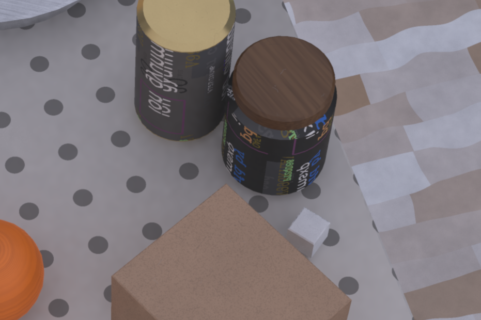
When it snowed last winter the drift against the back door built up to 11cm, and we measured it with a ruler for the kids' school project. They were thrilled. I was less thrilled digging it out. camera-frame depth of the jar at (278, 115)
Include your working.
Physical span ≈ 7.2 cm
Edges: (225, 107), (332, 123)
Span in the image = √((332 - 225)² + (123 - 107)²) = 108 px
Focal length ≈ 1910 px
Depth = focal length × physical span / span in the image = 1910 × 7.2 / 108 = 127.3 cm
